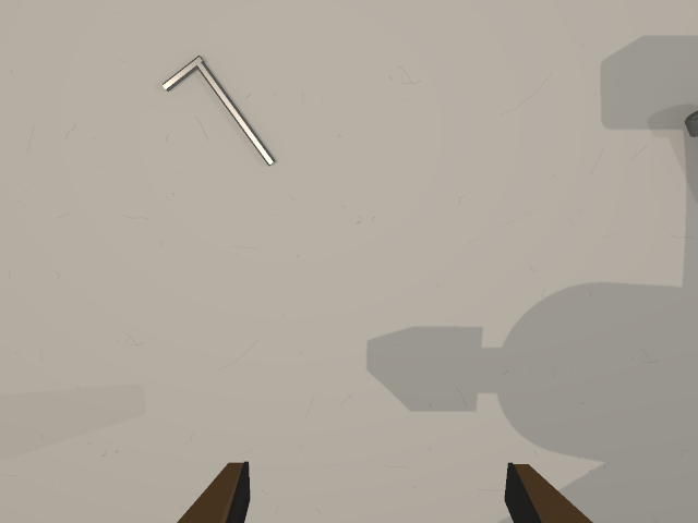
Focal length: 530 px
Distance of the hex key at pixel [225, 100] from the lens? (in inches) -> 8.4 inches
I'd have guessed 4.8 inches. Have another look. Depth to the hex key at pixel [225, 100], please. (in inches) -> 8.4 inches
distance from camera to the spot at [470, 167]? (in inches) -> 8.8 inches
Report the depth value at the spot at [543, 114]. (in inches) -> 8.6 inches
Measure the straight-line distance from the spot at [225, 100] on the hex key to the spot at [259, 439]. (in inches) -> 6.1 inches
